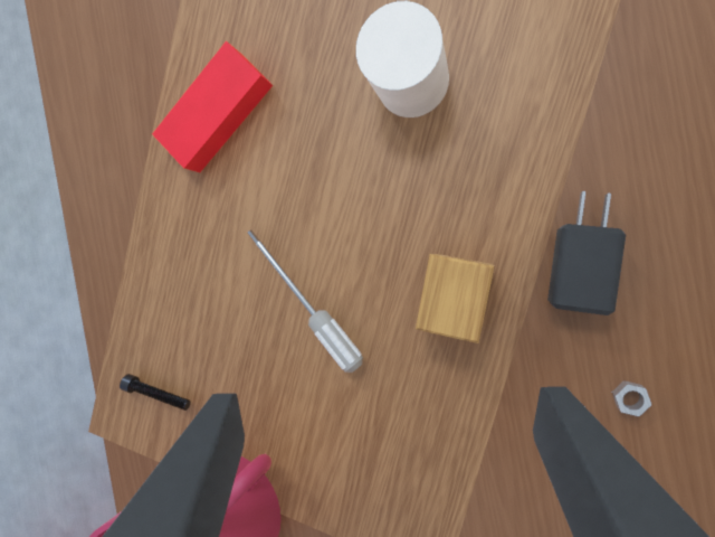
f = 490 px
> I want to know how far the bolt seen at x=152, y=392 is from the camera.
about 14 inches
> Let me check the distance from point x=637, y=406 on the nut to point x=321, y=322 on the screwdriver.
about 7 inches
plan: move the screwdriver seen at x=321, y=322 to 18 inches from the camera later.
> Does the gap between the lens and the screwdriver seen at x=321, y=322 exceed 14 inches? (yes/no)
no
